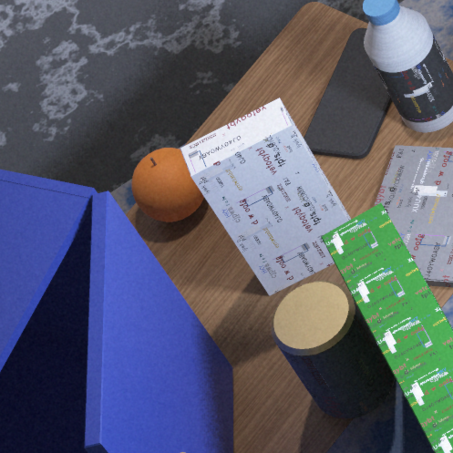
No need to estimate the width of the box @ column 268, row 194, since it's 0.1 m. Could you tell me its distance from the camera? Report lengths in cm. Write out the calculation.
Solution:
Real size = 10.0 cm (given)
Edge pixels: (223, 225), (320, 168)
Size in the image = √((320 - 223)² + (225 - 168)²) = 113 px
Focal length ≈ 2680 px
Distance = focal length · real size / size in the image = 2680 · 10.0 / 113 = 237.2 cm
